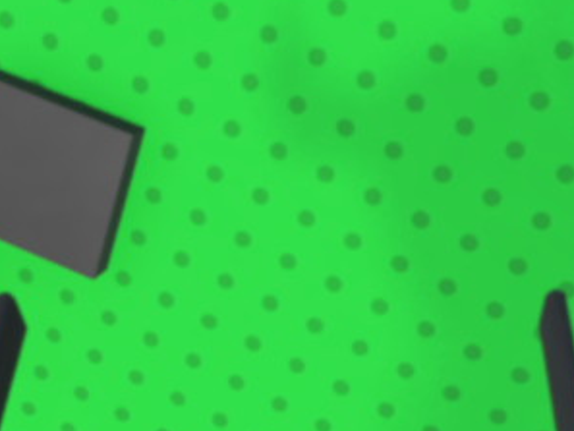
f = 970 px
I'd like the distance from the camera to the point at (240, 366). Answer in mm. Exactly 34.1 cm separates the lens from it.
341 millimetres
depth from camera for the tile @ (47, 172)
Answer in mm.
327 millimetres
